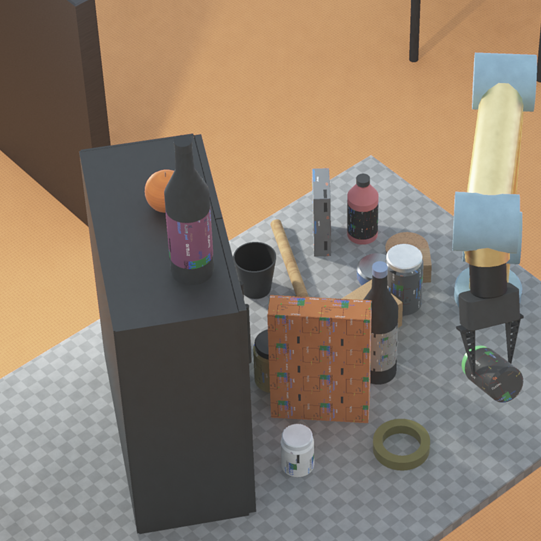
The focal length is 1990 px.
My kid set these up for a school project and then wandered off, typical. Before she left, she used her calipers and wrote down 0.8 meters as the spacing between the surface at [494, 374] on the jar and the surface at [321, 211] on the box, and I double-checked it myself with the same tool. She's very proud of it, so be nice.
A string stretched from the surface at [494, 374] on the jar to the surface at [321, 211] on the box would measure 0.8 meters.
